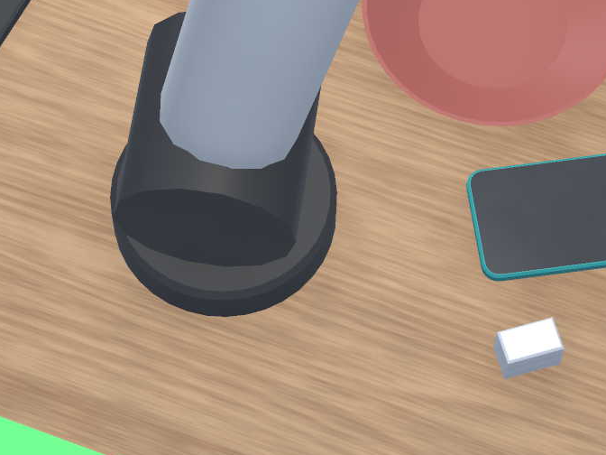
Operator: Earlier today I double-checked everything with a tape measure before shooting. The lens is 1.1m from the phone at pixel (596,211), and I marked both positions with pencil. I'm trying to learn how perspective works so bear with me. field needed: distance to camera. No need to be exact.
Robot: 1.1m
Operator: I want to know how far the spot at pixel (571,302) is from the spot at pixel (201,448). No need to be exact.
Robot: About 0.2m
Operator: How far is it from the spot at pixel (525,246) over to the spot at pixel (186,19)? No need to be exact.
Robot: About 0.2m
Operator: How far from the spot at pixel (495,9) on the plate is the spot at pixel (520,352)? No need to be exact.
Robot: About 0.2m
